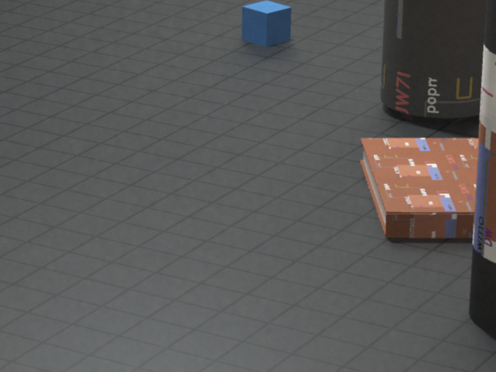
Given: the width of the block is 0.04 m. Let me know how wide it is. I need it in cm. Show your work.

Physical size ≈ 4.0 cm (as stated)
No estimate is needed, so the answer is 4.0 cm.
